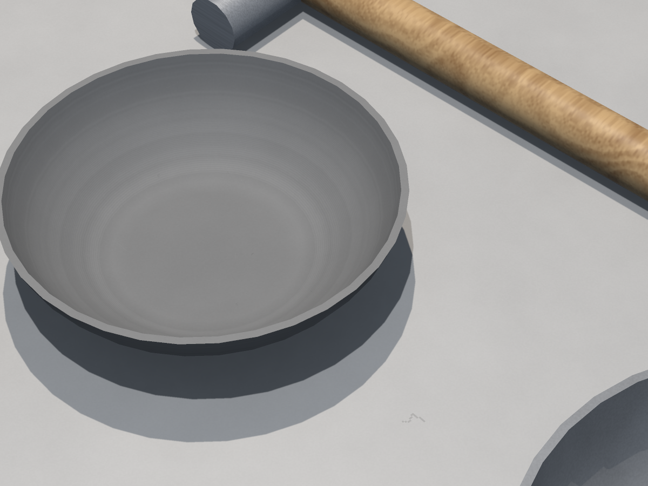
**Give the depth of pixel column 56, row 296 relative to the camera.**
56.3 centimetres

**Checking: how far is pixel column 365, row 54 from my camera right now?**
69.2 centimetres

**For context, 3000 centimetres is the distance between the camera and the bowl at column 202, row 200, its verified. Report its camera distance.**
It looks closer to 62.4 centimetres, so I'd double-check that 3000 centimetres.

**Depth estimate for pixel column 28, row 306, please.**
59.2 centimetres

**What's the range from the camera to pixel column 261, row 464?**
54.3 centimetres

